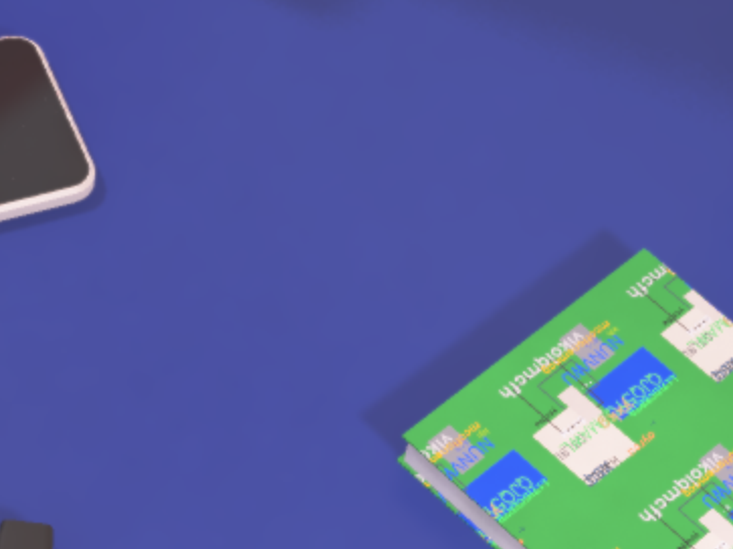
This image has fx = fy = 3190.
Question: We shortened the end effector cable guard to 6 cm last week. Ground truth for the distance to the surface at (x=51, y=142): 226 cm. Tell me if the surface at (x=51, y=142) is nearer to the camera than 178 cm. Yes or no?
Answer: no

